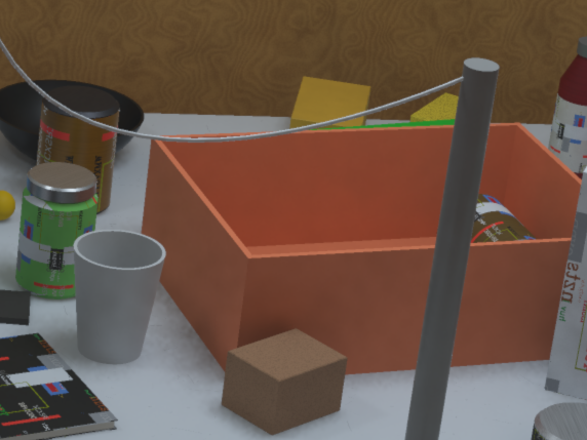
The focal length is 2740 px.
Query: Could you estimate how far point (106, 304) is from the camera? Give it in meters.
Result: 2.34 metres
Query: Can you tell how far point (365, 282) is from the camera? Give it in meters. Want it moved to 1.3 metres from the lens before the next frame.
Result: 2.38 metres
